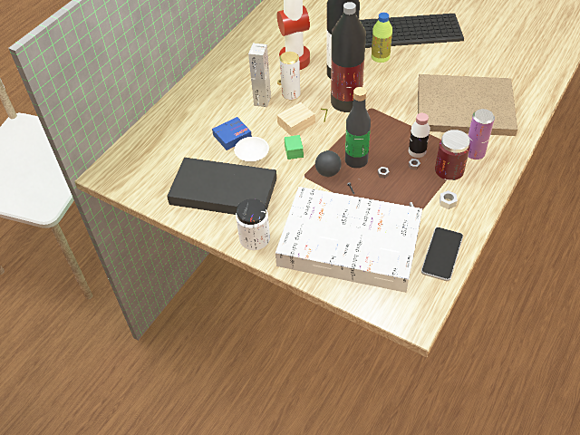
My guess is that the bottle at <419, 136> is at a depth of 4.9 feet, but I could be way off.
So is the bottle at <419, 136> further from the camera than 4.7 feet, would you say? yes
